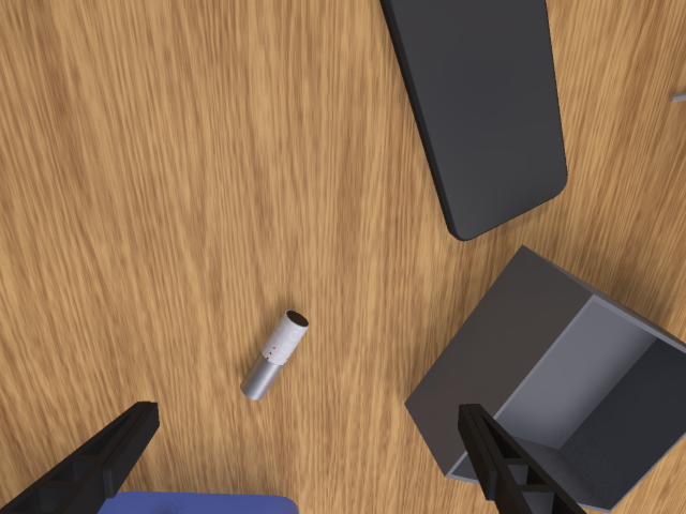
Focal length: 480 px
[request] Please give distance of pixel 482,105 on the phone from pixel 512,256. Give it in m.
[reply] 0.1 metres
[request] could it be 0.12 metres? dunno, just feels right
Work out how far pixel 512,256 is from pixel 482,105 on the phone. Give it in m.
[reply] 0.1 metres
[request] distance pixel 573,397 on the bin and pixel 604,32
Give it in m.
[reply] 0.25 metres
